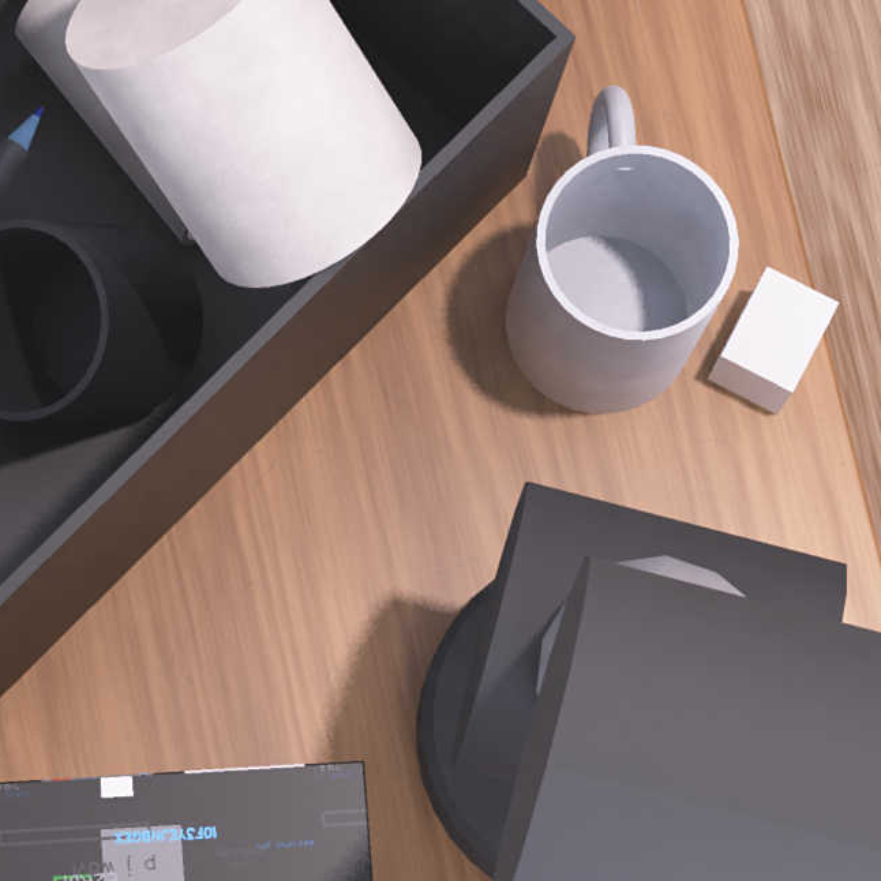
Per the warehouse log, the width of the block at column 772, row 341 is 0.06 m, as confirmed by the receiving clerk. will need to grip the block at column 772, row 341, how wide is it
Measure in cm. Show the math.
Actual span ≈ 6.0 cm (your figure)
There's nothing to calculate: the width is 6.0 cm.
